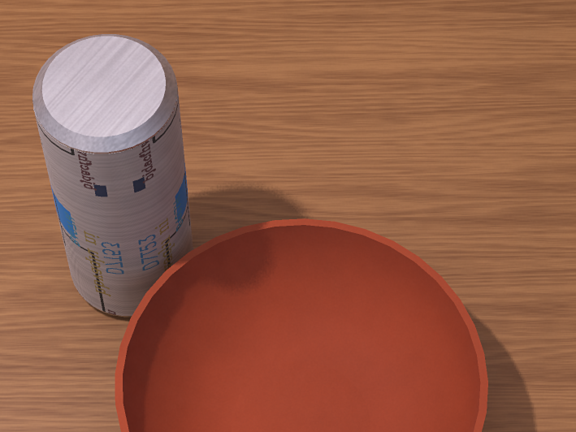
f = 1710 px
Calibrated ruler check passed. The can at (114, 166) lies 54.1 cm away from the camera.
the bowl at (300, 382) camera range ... 61.4 cm
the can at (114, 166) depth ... 54.1 cm
